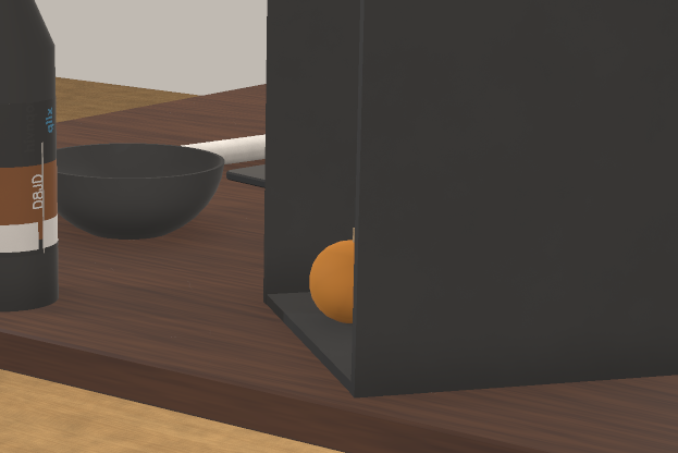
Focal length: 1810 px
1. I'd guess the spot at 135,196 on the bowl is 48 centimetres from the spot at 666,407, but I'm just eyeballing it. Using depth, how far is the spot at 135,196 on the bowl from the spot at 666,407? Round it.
53 centimetres
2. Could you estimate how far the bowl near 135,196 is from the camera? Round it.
148 centimetres
